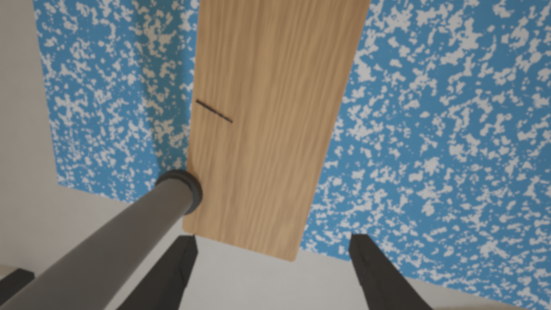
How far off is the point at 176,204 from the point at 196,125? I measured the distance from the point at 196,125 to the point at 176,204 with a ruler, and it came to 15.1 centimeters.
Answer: 15.1 centimeters
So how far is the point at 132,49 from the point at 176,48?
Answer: 8.6 centimeters
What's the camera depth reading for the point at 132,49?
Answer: 43.1 centimeters
